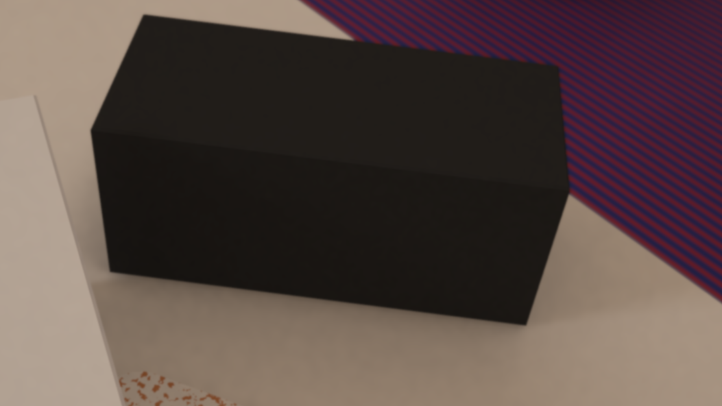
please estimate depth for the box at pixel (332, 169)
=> 274 millimetres.
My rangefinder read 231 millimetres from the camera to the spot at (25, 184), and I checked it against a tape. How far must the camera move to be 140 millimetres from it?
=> 91 millimetres.
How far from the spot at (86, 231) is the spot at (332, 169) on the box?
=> 101 millimetres.
